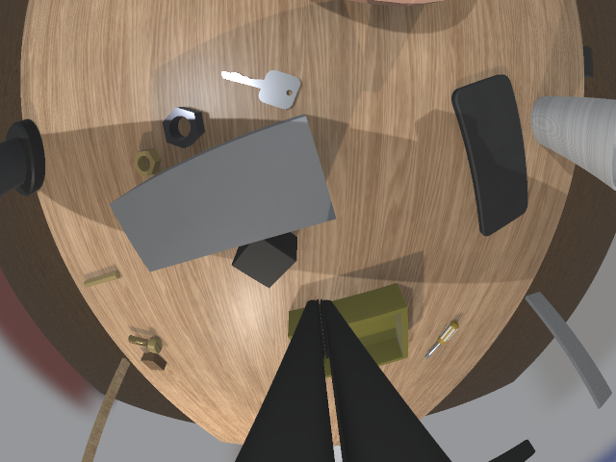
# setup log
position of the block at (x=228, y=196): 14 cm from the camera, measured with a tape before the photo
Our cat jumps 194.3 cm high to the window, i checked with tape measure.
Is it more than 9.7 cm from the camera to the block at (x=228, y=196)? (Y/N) Y
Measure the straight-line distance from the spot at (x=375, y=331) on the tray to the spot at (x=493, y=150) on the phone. 27.2 cm
